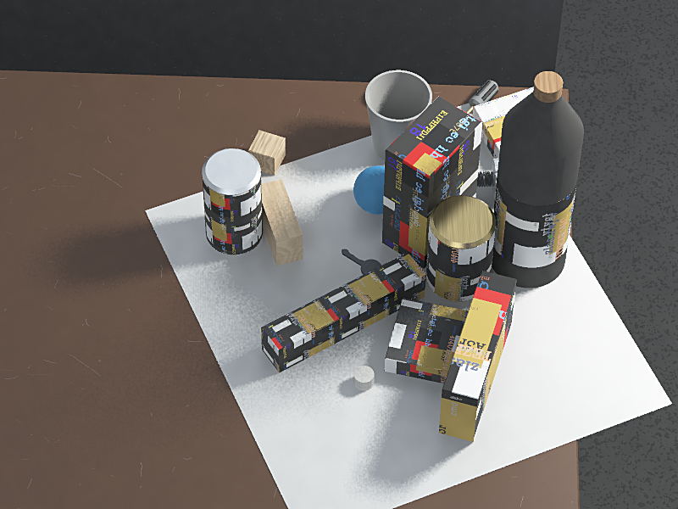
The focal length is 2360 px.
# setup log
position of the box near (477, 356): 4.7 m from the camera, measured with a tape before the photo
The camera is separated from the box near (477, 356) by 4.7 m.
